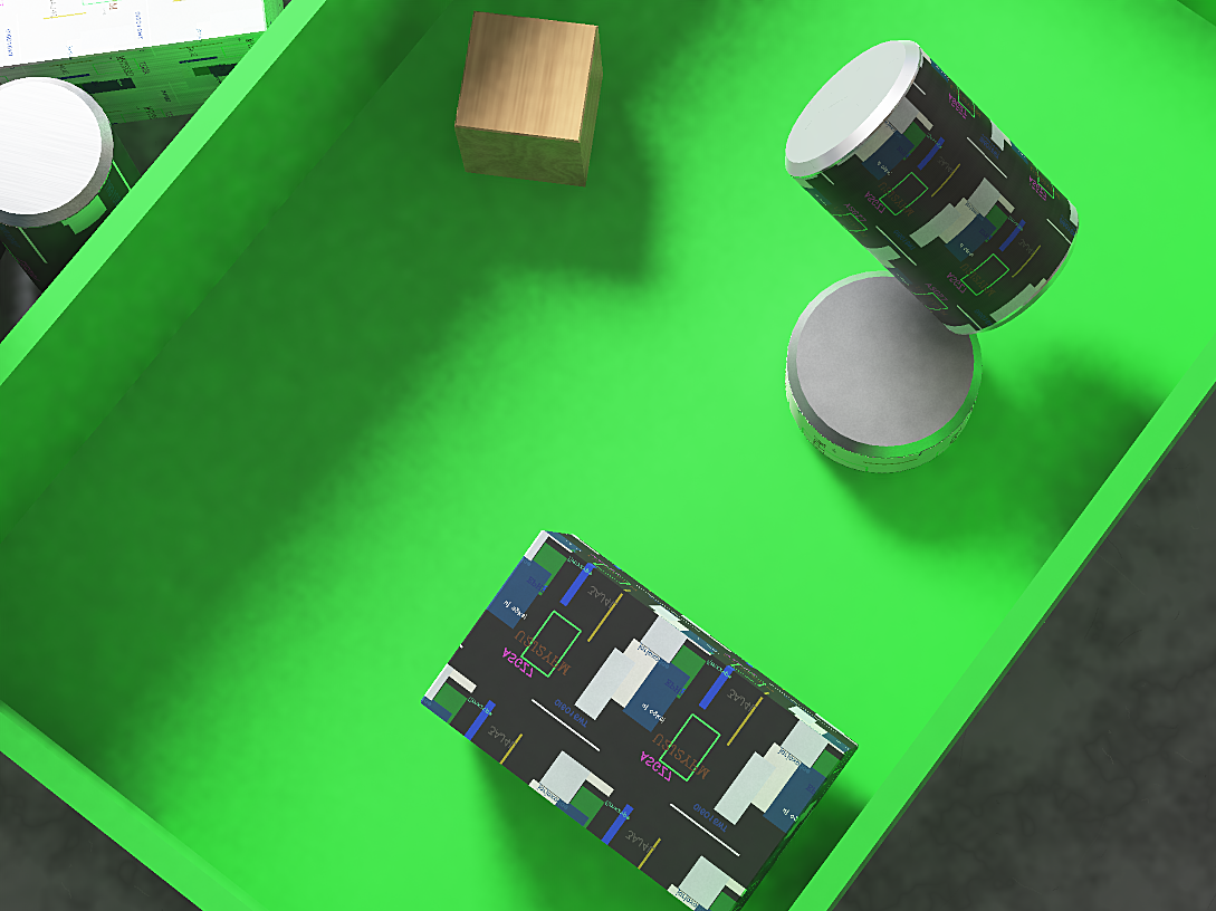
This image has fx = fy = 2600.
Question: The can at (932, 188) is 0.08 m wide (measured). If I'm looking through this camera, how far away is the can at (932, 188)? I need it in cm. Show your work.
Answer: True span ≈ 8.0 cm (from the question)
Opposite edges: (870, 253), (996, 126)
Apparent span = √((996 - 870)² + (253 - 126)²) = 179 px
Distance from the camera = focal length × true span / apparent span = 2600 × 8.0 / 179 = 116.2 cm
